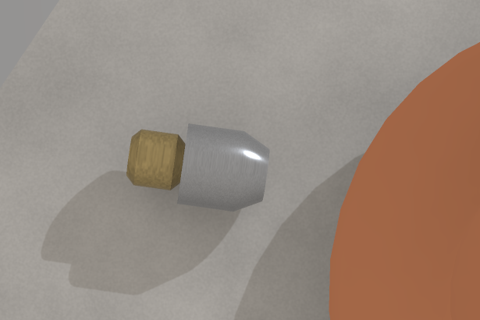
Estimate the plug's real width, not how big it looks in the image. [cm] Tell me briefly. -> For the plug, the width is 2.1 centimetres.
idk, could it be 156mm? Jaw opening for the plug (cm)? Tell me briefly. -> Edge to edge, the plug spans 2.1 centimetres.
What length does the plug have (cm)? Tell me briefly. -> Along its longest axis, the plug measures 3.5 centimetres.
